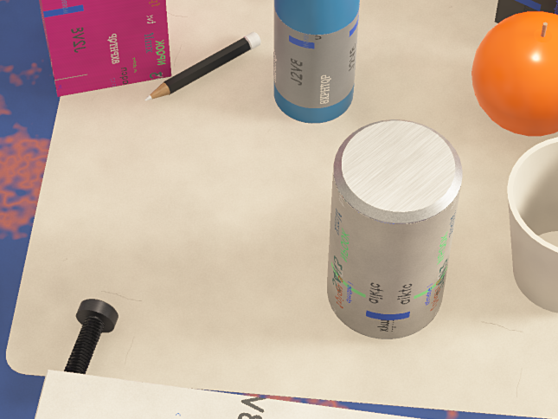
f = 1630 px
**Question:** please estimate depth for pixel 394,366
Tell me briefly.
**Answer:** Maybe 905 millimetres.

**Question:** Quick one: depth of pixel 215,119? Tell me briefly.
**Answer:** Depth: 1004 millimetres.

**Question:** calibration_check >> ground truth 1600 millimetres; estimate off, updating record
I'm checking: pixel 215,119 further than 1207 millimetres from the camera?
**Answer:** Yes

